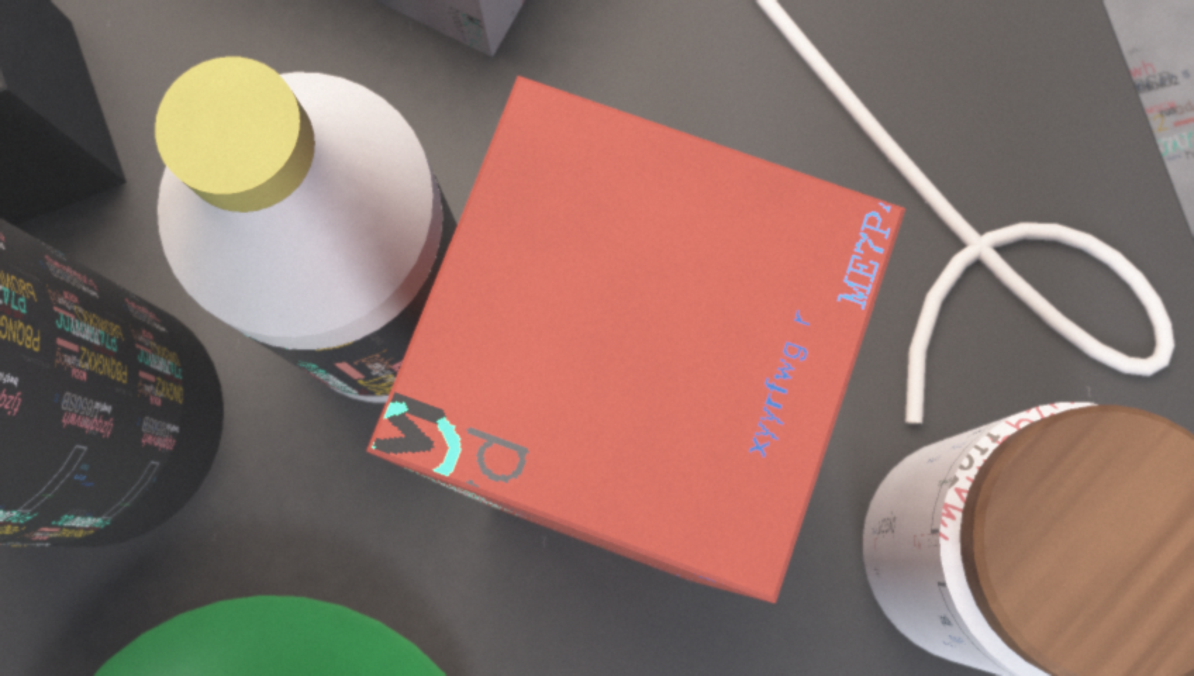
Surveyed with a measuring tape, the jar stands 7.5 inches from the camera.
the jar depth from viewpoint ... 7.5 inches
